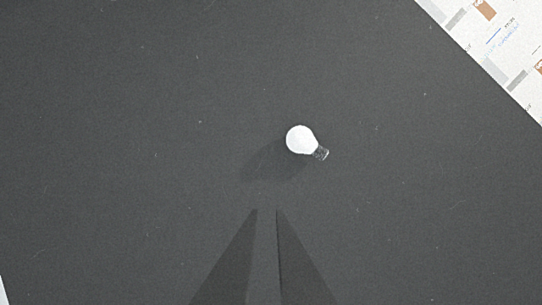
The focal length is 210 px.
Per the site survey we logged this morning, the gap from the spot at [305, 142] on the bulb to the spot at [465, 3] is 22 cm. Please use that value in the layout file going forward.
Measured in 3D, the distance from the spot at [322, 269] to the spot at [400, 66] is 25 cm.
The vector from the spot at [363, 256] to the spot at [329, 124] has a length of 16 cm.
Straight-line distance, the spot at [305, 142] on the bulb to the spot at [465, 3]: 22 cm.
